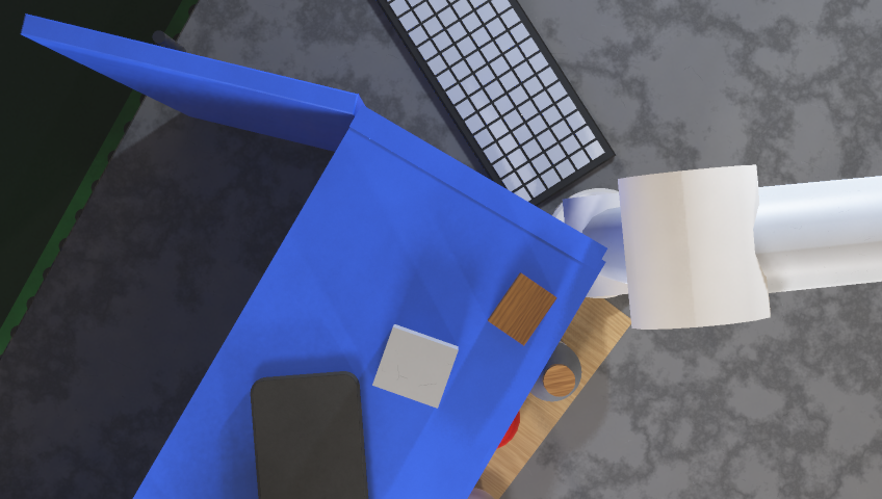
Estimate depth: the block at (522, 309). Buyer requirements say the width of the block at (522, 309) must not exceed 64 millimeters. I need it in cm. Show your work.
True span: about 2.9 cm
Edges: (503, 296), (540, 321)
Span in pixels = sqrt((540 - 503)^2 + (321 - 296)^2) = 45 px
Focal length: about 1450 px
Distance from the camera = focal length * true span / span in pixels = 1450 * 2.9 / 45 = 93.4 cm
